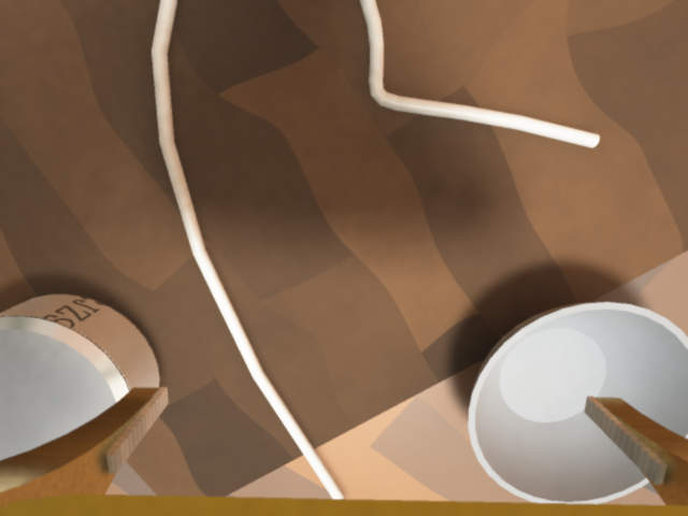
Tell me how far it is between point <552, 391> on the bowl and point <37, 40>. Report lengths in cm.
Around 28.8 cm
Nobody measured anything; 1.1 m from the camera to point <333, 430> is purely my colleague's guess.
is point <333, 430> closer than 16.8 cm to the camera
No
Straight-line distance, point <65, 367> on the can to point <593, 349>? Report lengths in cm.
Around 24.4 cm
